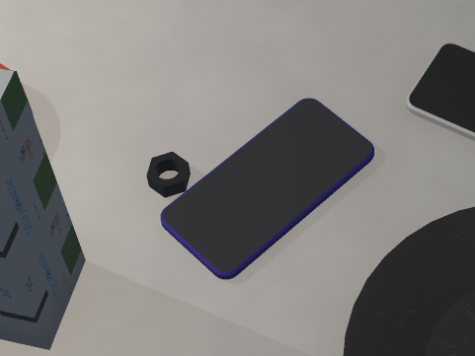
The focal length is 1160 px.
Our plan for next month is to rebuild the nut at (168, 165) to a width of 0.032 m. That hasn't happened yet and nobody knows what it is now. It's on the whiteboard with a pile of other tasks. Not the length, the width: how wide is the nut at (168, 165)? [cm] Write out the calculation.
Distance from the camera ≈ 77.6 cm
Edge pixels: (148, 180), (189, 168)
Size in pixels = √((189 − 148)² + (180 − 168)²) = 43 px
Physical size = distance from the camera × size in pixels ÷ focal length = 77.6 × 43 ÷ 1160 = 2.9 cm
